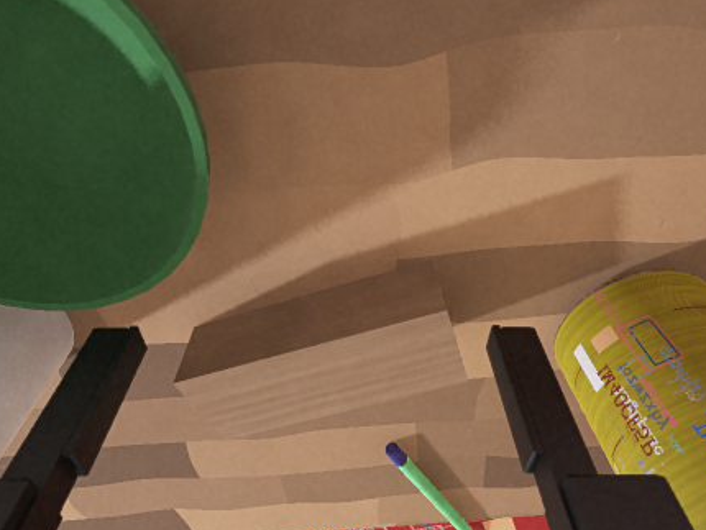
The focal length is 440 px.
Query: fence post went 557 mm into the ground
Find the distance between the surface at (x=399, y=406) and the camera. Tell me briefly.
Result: The depth of the surface at (x=399, y=406) is 245 mm.
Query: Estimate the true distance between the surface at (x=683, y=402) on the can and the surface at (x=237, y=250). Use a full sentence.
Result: Measured point to point, the surface at (x=683, y=402) on the can and the surface at (x=237, y=250) are 168 mm apart.
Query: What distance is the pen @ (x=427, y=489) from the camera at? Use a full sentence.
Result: Relative to the camera, the pen @ (x=427, y=489) sits at a depth of 284 mm.
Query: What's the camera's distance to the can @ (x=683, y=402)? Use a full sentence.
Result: Along the camera's viewing axis, the can @ (x=683, y=402) is 146 mm out.
